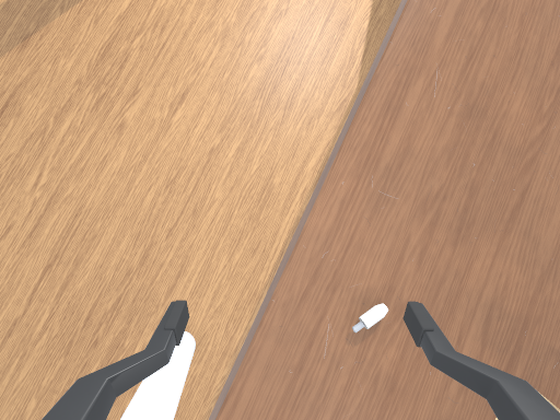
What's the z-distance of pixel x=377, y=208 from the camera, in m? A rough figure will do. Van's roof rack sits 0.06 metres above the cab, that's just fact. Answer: About 0.27 metres
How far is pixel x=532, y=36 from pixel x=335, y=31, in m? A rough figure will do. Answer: About 0.81 metres
